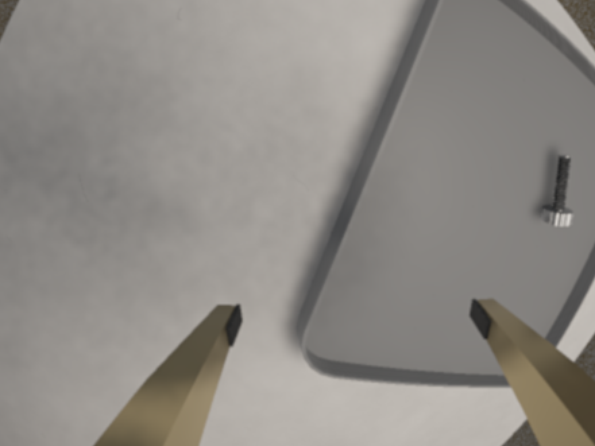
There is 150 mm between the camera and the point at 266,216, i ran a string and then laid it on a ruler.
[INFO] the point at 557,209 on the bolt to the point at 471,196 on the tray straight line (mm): 55
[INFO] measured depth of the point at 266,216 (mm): 150
